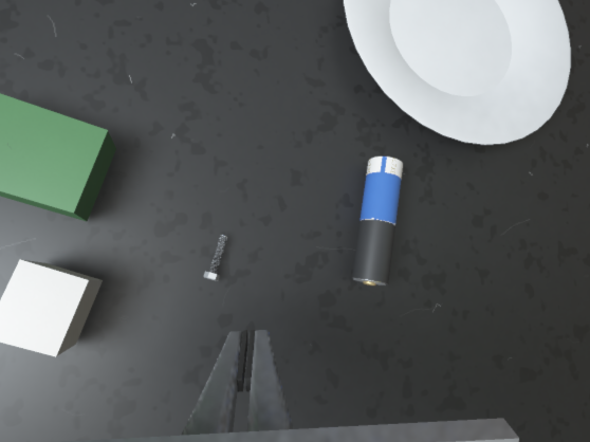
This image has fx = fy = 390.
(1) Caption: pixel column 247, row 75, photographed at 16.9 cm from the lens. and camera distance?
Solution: 16.9 cm
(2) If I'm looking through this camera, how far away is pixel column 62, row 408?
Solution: Roughly 13.2 cm
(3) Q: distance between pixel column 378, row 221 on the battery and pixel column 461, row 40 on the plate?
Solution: Roughly 11.5 cm
